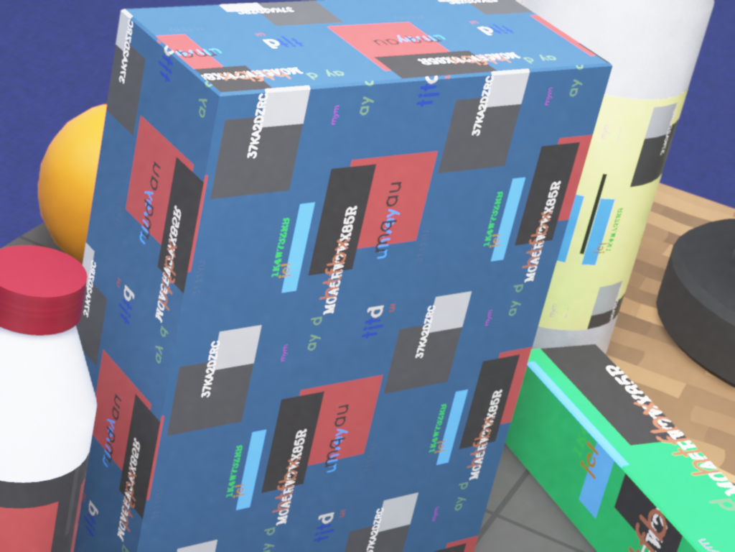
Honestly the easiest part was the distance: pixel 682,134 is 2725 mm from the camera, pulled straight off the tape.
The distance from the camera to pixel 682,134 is 2725 mm.
